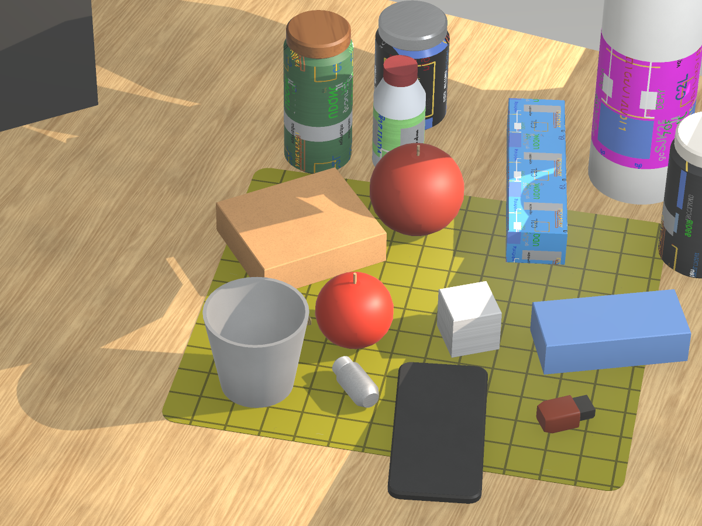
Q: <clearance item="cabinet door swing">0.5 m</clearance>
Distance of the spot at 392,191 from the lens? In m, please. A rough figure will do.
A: 2.1
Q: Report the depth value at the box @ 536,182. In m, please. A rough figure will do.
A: 2.1
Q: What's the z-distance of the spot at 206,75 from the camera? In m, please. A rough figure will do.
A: 2.3
